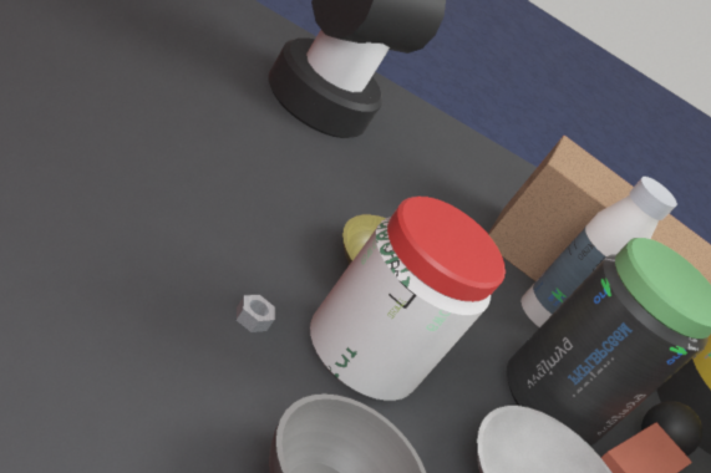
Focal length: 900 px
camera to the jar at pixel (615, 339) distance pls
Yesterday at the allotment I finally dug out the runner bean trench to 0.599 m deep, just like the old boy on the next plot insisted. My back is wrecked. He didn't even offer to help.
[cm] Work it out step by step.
Actual size ≈ 13.0 cm
Opposite edges: (544, 412), (691, 265)
Size in the image = √((691 - 544)² + (412 - 265)²) = 208 px
Depth = focal length × actual size / size in the image = 900 × 13.0 / 208 = 56.2 cm
